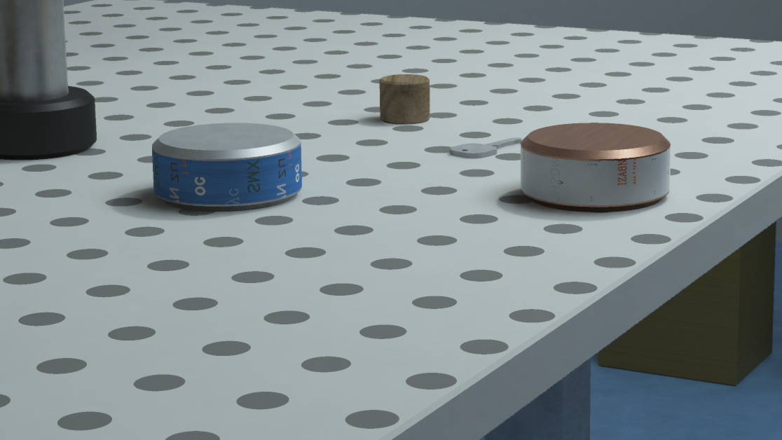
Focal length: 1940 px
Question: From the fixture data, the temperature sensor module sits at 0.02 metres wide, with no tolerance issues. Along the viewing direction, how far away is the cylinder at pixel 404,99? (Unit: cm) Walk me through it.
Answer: True size: about 3.3 cm
Edge pixels: (380, 99), (429, 99)
Size in pixels = 429 - 380 = 49 px
Depth = focal length * true size / size in pixels = 1940 * 3.3 / 49 = 130.7 cm
